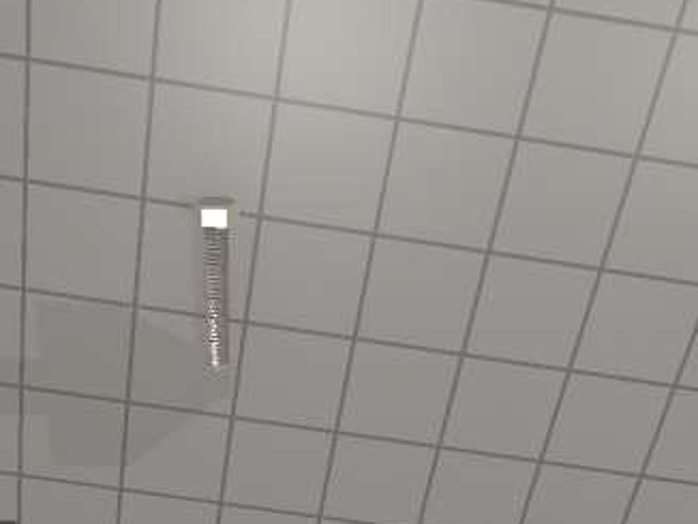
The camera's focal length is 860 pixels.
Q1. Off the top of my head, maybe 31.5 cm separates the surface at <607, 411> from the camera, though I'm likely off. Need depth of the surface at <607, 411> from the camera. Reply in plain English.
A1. Its depth is about 22.6 cm.

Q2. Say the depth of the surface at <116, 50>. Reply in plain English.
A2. It's about 19.2 cm away.

